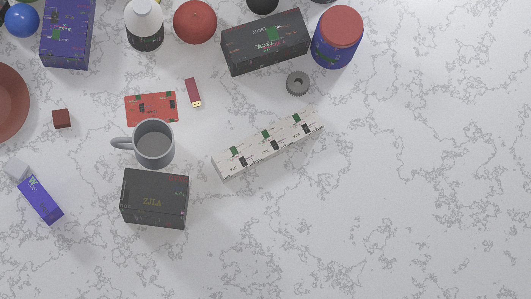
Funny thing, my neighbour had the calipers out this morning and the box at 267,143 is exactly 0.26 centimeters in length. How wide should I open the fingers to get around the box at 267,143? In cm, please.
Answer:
About 5 centimeters
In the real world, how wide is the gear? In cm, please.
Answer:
About 4 centimeters
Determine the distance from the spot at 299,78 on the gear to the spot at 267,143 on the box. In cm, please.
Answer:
About 13 centimeters
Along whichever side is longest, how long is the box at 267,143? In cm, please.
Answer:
Roughly 19 centimeters. The 0.26 centimeters figure must have the wrong number or unit.
